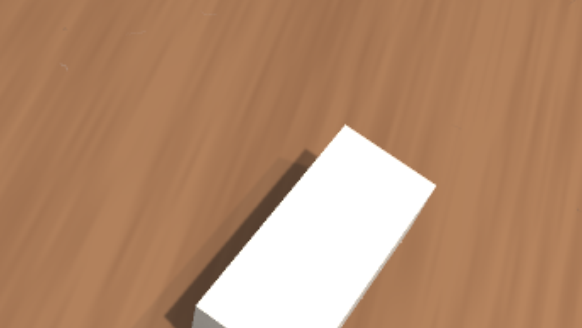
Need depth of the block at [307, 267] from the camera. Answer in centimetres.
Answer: 21.3 centimetres
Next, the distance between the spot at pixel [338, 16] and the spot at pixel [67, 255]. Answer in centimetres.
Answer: 11.9 centimetres
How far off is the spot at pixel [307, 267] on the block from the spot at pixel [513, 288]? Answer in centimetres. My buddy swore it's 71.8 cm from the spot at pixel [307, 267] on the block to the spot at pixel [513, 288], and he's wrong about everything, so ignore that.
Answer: 7.1 centimetres
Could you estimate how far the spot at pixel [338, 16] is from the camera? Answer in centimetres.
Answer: 29.1 centimetres
